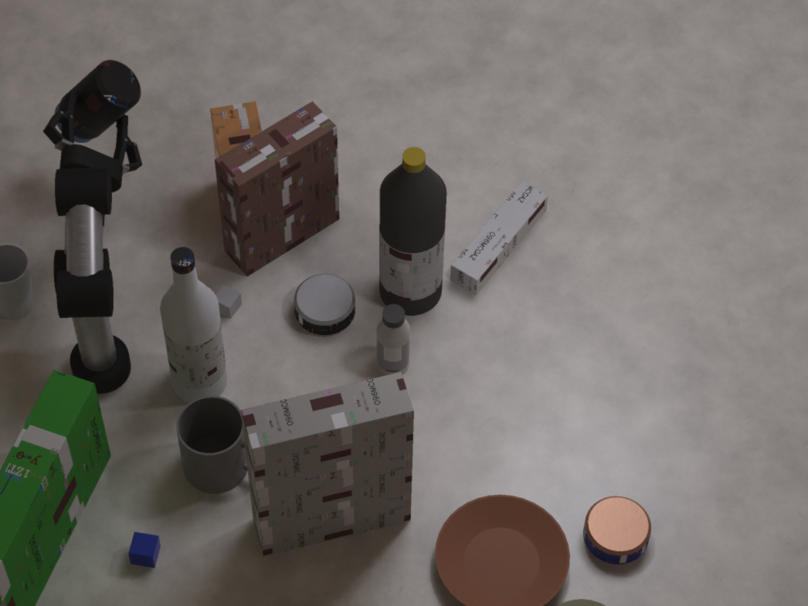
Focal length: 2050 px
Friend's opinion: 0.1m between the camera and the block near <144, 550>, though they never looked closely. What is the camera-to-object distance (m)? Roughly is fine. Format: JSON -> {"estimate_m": 2.6}
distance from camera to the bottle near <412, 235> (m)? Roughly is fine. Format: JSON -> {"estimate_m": 2.7}
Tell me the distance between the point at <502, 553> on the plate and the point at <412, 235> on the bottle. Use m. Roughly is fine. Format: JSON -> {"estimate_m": 0.4}
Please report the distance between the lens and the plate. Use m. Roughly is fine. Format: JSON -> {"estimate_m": 2.7}
